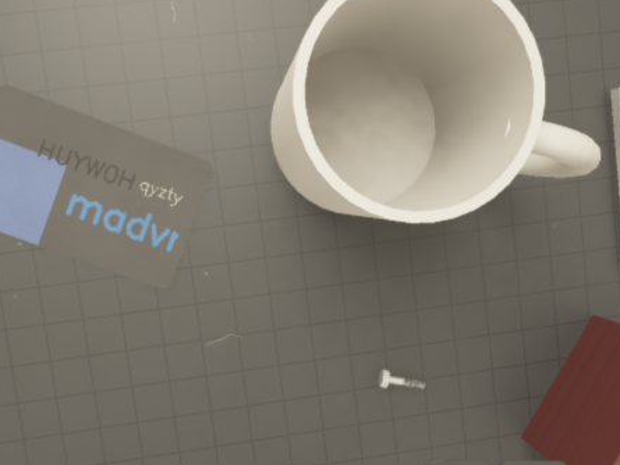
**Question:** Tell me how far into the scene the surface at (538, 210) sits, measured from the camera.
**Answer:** 11.6 in

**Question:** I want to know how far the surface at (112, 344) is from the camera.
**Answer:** 10.9 in

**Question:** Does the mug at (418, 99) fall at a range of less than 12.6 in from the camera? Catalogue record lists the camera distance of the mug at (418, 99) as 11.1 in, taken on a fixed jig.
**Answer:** Yep

